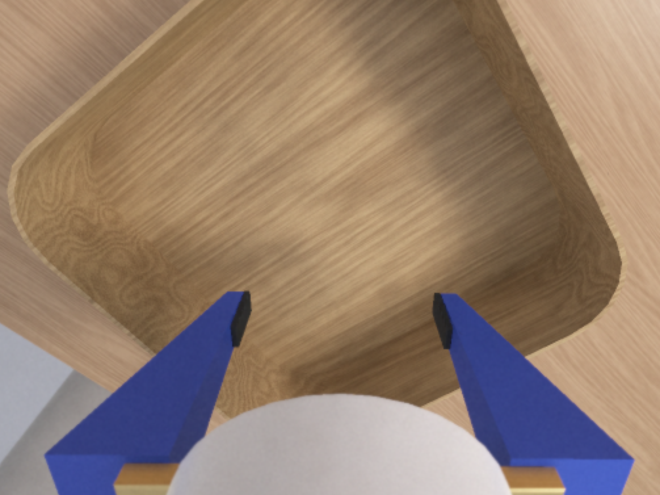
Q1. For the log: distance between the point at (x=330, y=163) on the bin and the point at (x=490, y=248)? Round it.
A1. approx. 10 centimetres

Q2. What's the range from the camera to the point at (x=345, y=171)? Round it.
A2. approx. 21 centimetres

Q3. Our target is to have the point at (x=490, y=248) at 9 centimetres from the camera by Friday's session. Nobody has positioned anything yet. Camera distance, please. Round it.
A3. approx. 23 centimetres

